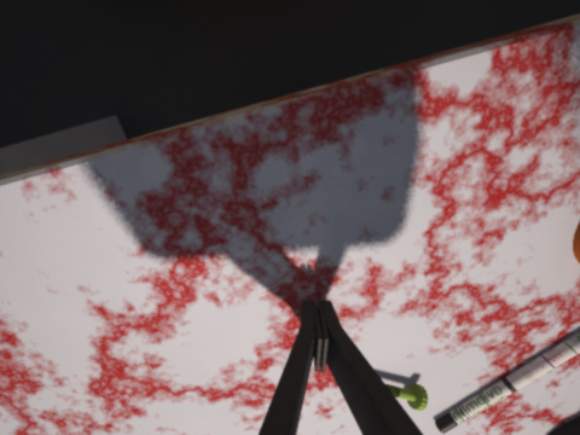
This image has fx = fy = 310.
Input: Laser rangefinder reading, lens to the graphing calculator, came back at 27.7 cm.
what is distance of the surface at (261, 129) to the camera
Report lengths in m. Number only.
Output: 0.123
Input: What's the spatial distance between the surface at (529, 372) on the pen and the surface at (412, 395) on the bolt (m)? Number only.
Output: 0.075
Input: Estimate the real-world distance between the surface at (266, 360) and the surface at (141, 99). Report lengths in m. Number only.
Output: 0.854
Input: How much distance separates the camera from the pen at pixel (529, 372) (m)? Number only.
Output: 0.197
